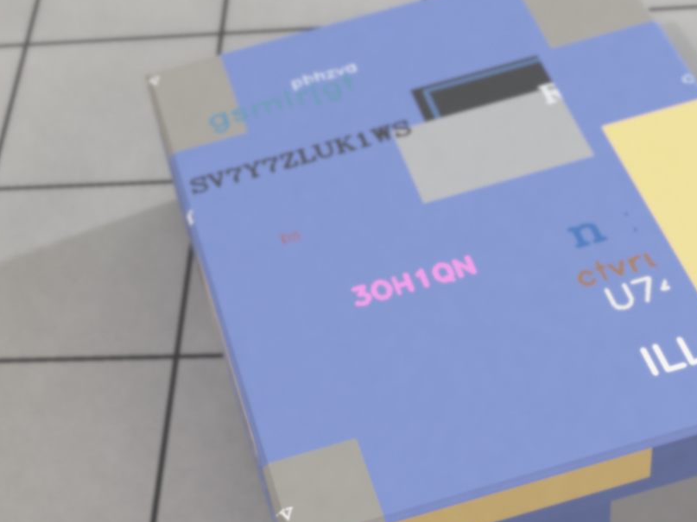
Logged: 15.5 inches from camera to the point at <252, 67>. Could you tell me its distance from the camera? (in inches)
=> 15.5
